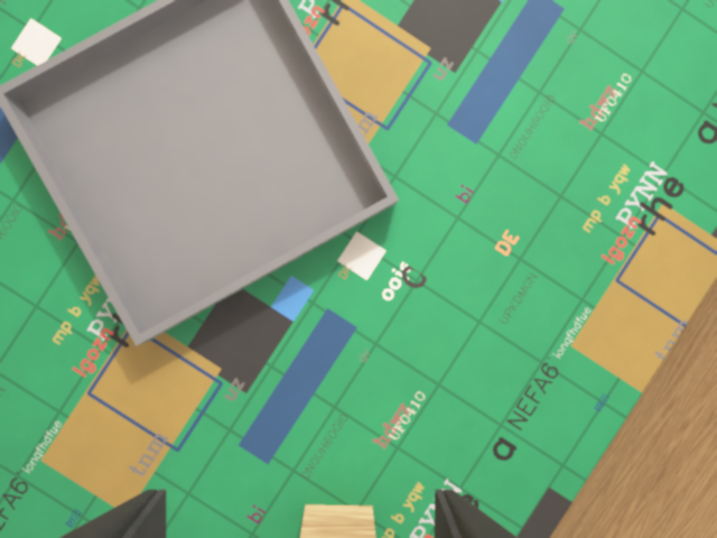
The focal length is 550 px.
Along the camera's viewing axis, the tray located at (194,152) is 26 centimeters out.
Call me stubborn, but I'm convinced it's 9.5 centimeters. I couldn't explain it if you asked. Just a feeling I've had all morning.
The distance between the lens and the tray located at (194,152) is 26 centimeters.
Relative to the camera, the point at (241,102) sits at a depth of 26 centimeters.
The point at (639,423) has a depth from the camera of 118 centimeters.
